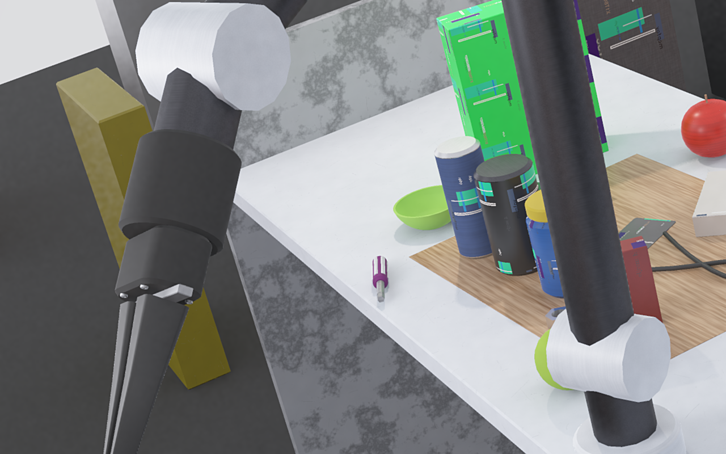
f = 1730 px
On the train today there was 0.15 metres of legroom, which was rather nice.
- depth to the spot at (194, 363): 3.59 metres.
